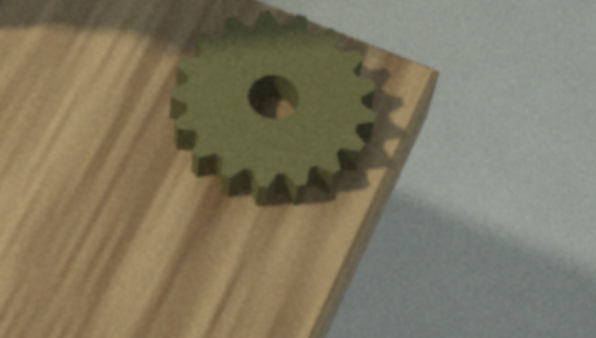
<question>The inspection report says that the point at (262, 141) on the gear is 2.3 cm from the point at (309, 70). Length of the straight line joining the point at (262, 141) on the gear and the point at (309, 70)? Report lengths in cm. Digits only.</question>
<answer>2.3</answer>
